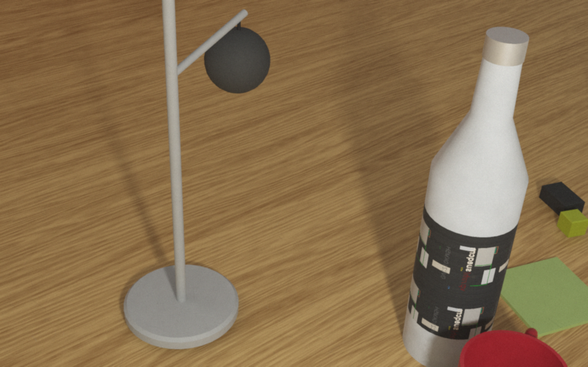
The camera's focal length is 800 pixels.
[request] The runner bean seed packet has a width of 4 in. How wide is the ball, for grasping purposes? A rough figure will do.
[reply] Looks like 2 in.
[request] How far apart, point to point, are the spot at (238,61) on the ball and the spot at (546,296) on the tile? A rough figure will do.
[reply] 15 in or so.
